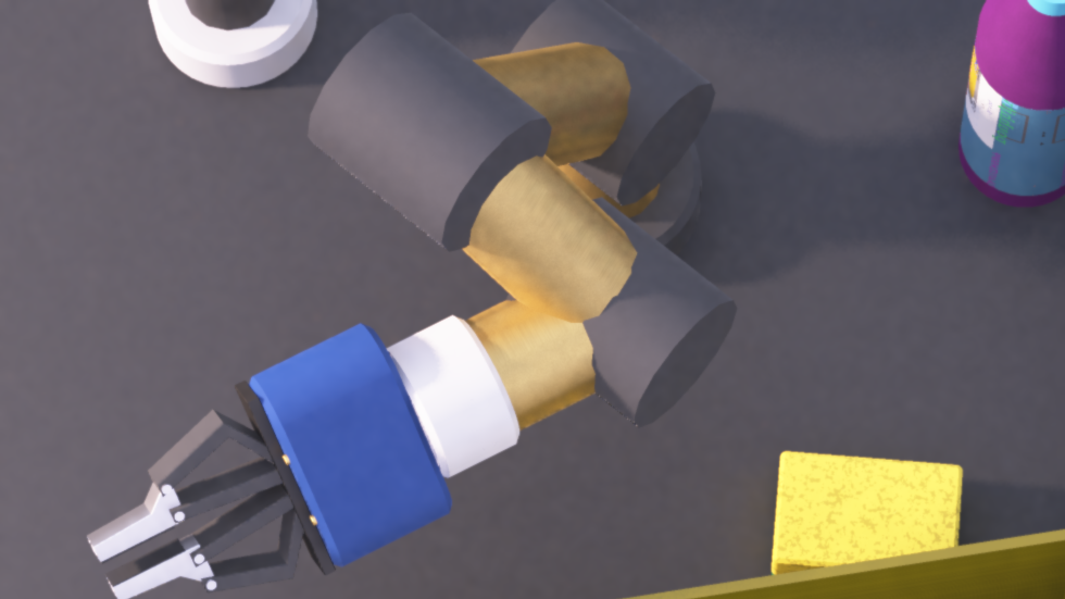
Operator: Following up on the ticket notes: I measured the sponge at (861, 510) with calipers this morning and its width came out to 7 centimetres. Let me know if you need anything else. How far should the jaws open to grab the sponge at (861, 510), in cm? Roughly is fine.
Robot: 7 centimetres
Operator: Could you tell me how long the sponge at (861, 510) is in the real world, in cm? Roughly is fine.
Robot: 12 centimetres end to end.
